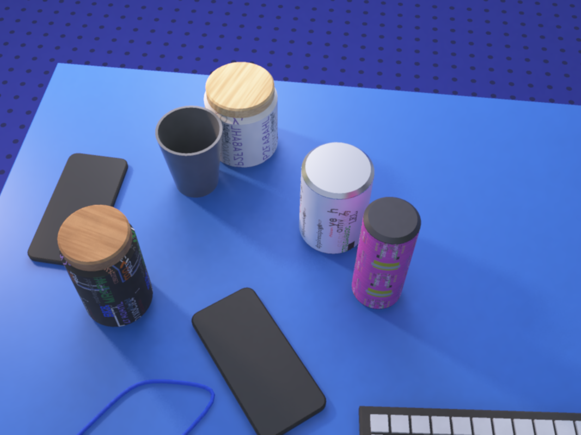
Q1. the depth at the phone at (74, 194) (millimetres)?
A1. 802mm

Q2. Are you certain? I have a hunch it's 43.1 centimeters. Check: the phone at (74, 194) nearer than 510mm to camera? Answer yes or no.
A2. no

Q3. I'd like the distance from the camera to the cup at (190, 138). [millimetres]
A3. 807mm

